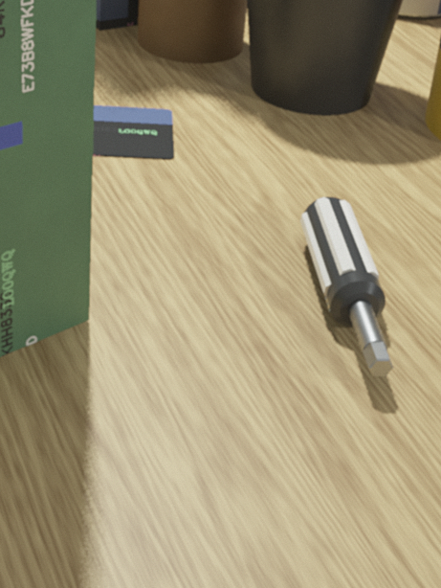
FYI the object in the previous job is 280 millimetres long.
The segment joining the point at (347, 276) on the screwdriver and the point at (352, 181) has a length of 117 millimetres.
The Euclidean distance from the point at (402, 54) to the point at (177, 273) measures 282 millimetres.
